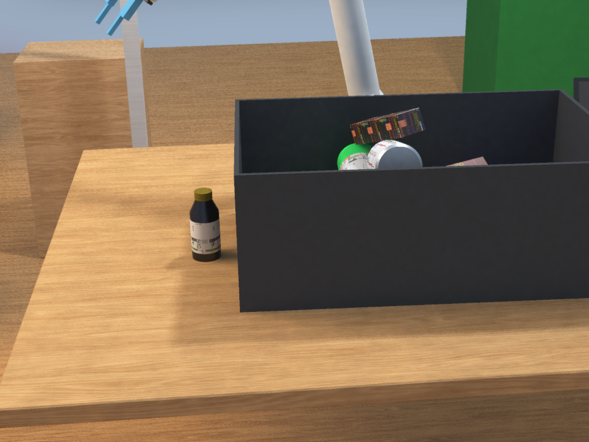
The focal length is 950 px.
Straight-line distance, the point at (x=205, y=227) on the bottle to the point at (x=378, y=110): 1.3 feet.
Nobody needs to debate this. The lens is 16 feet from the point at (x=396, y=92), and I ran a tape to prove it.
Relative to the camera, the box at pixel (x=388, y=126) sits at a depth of 5.1 feet.
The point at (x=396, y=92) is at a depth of 16 feet.
